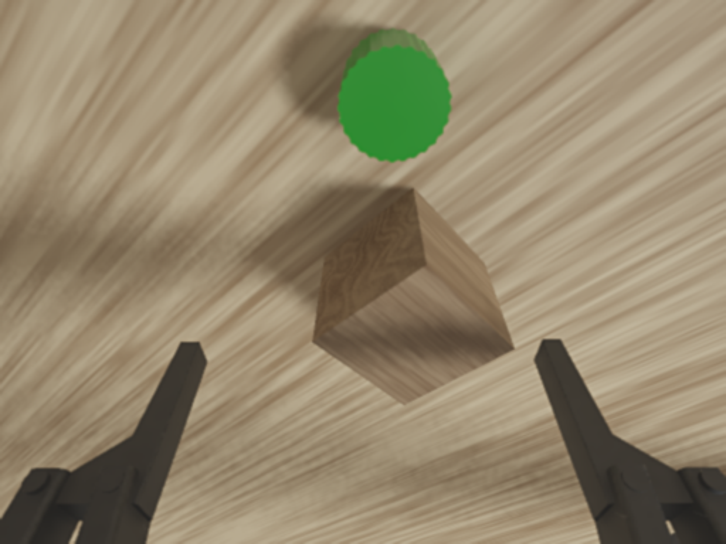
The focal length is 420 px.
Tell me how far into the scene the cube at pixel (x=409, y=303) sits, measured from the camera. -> 10.7 centimetres.
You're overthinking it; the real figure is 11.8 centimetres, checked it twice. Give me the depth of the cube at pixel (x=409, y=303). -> 11.8 centimetres.
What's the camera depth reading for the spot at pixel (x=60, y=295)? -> 17.8 centimetres.
